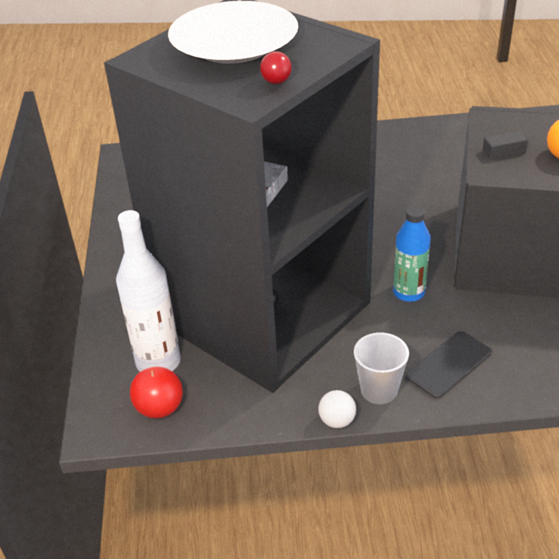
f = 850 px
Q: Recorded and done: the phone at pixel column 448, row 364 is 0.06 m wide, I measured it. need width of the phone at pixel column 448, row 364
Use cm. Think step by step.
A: Physical size ≈ 6.0 cm (from the question)
So the width is 6.0 cm.
